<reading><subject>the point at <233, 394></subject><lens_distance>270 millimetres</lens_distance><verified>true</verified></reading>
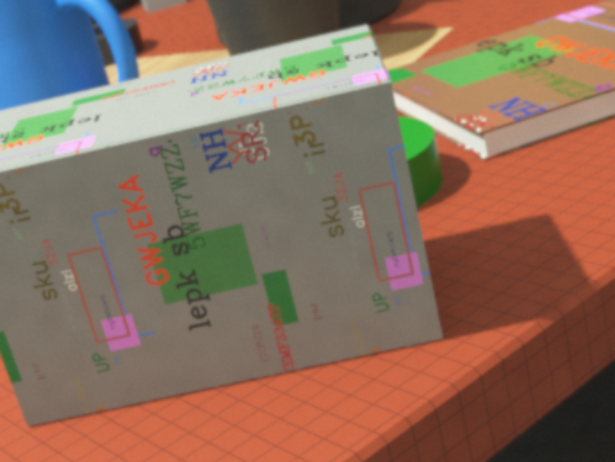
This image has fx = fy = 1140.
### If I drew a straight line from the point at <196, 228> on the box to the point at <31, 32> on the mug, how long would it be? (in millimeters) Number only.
208

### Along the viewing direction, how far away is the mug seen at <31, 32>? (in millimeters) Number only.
435

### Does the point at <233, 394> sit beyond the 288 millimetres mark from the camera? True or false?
false

